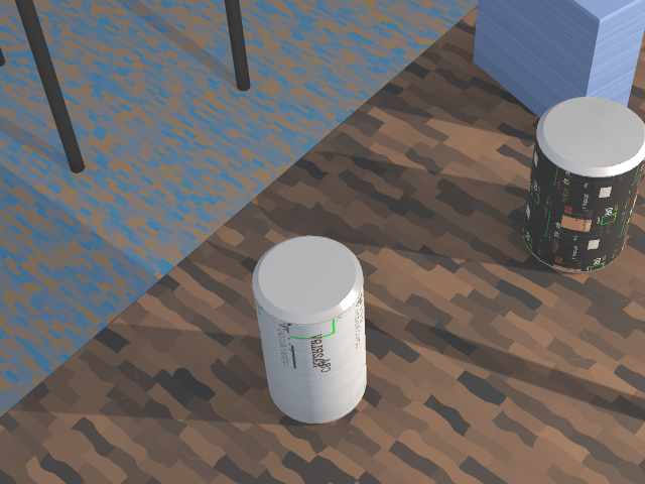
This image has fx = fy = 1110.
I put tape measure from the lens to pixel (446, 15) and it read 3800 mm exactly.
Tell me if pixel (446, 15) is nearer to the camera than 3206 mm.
no

